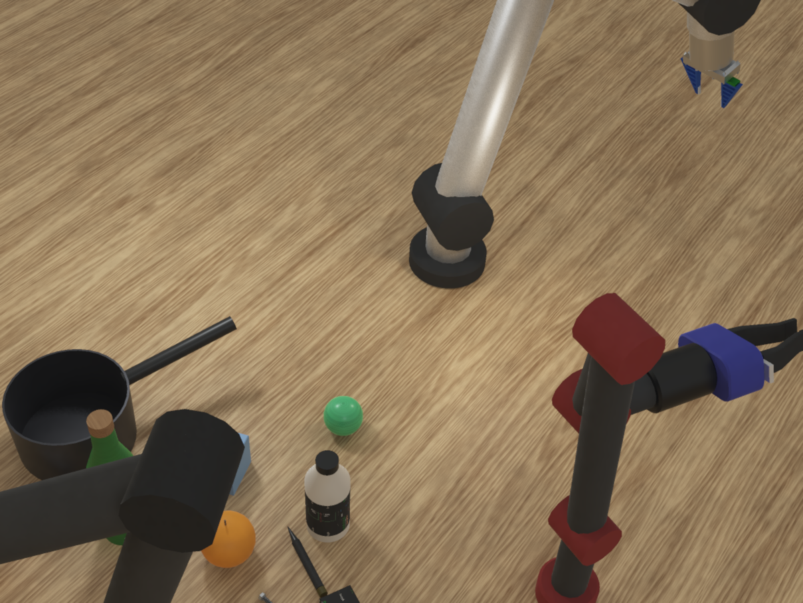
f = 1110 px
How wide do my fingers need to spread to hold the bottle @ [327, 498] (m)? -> I'd estimate 0.06m.
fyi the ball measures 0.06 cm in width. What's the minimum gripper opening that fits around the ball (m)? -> About 0.06m, going by the photo. Is 0.06 cm a typo?
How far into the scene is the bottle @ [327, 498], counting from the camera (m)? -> Depth: 1.41m.
